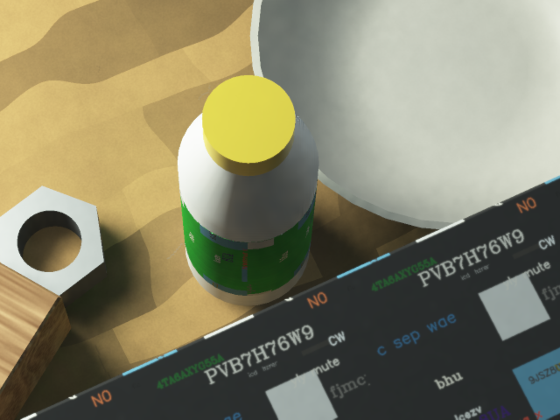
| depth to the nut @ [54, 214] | 769 millimetres |
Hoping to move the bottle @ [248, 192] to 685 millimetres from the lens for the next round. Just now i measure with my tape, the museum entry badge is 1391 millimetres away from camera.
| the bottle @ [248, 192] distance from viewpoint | 665 millimetres |
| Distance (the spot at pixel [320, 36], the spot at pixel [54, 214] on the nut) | 128 millimetres |
